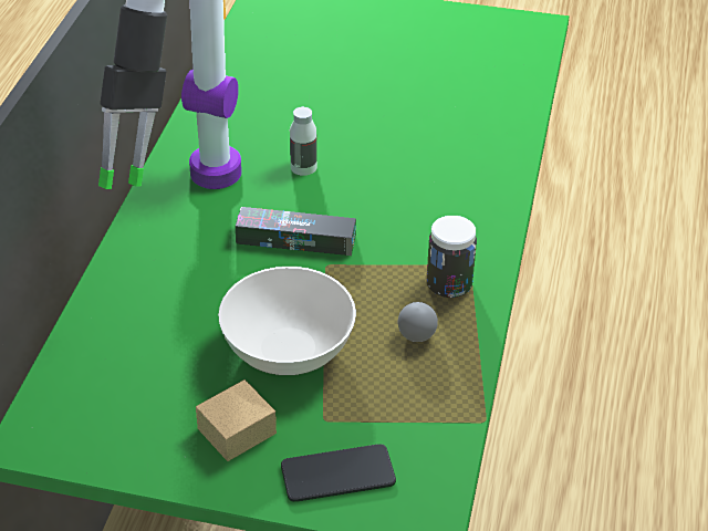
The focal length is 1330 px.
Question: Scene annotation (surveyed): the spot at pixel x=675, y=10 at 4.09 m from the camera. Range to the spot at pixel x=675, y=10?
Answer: 4.09 m.

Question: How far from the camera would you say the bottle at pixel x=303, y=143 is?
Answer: 2.14 m.

